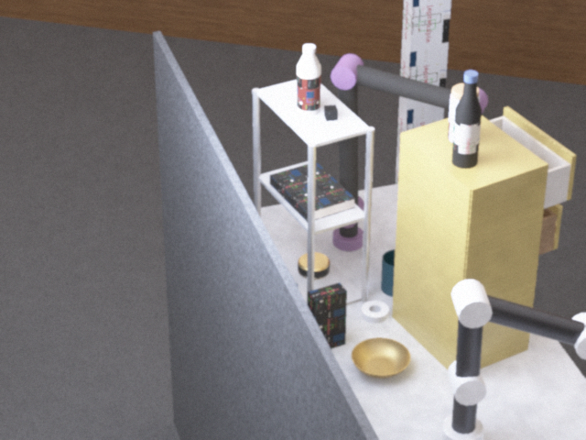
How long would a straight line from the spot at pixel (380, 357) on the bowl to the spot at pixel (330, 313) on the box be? 17 cm
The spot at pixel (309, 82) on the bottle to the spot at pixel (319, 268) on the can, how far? 57 cm
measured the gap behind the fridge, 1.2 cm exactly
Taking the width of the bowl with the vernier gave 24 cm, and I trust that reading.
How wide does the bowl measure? 24 cm
